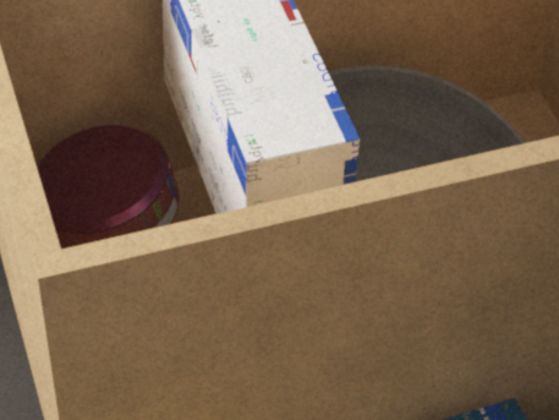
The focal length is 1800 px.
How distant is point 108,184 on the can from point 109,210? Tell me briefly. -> 20 millimeters
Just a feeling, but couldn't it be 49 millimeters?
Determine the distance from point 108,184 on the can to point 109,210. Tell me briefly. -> Close to 20 millimeters.
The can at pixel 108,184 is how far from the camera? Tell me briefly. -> 1036 millimeters from the camera.
